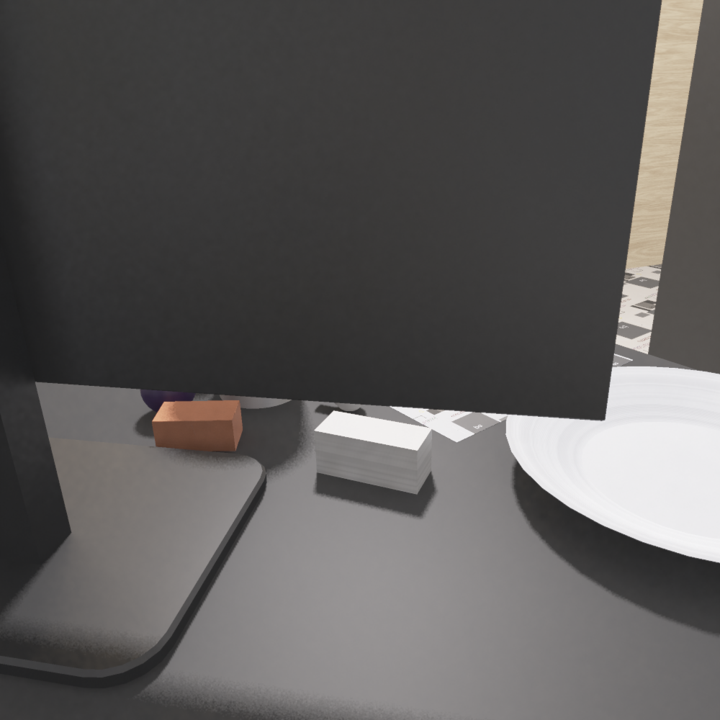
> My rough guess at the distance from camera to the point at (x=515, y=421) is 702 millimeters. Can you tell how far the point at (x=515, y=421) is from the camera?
413 millimeters
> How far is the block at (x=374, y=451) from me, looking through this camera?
385 millimeters
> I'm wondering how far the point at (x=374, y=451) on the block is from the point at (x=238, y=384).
121 millimeters
